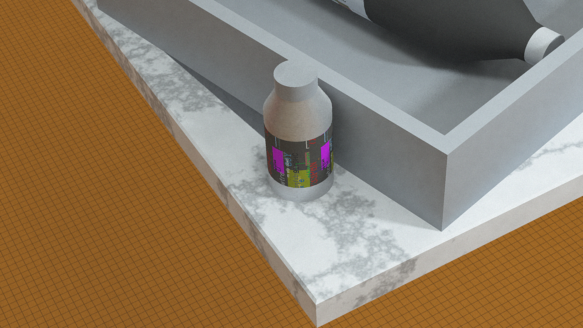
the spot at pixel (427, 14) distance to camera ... 0.834 m
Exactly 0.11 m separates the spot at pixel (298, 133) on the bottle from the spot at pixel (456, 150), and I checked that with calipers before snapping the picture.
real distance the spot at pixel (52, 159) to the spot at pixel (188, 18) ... 1.272 m
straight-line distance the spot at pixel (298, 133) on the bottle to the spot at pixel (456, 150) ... 0.11 m
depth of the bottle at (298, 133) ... 0.747 m
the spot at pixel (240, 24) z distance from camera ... 0.829 m
